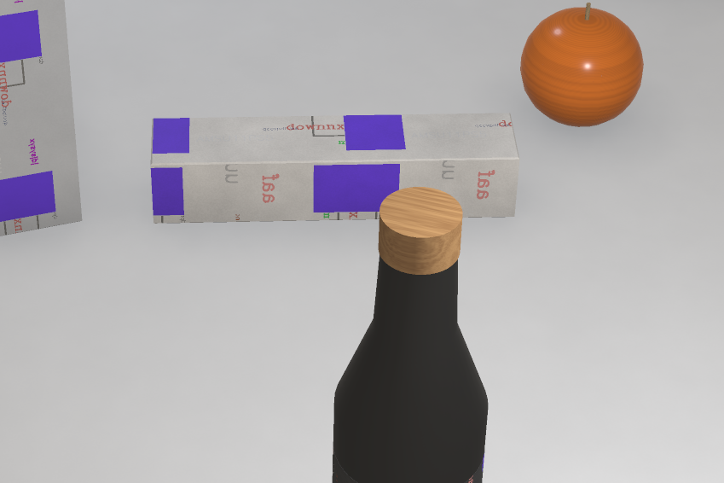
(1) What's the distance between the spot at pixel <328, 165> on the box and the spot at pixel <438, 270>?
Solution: roughly 35.3 centimeters
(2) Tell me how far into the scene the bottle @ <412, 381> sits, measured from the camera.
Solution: roughly 75.3 centimeters
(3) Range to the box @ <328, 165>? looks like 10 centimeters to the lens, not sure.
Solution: roughly 107.4 centimeters
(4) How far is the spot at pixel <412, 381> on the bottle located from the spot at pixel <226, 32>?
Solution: roughly 53.1 centimeters
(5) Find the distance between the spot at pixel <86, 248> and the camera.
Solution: roughly 107.4 centimeters
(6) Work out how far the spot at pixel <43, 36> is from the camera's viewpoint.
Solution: roughly 101.4 centimeters
